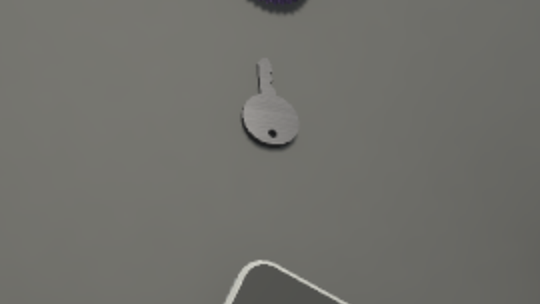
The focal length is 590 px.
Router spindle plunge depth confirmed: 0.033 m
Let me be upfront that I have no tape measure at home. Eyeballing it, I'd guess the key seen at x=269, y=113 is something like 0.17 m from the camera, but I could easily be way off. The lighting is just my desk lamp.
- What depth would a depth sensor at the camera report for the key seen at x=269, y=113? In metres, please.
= 0.249
